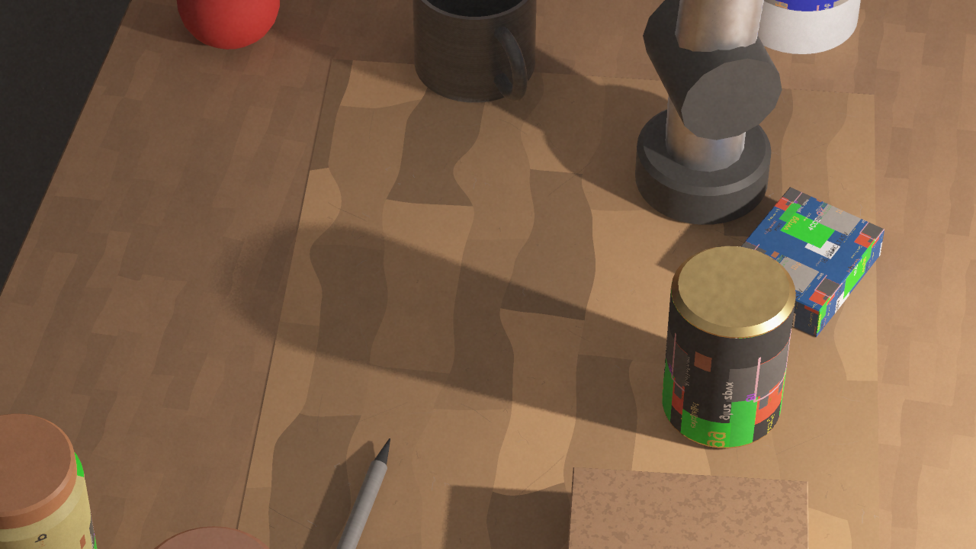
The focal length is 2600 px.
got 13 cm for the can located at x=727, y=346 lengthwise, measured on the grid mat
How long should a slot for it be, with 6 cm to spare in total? It works out to 19 cm.
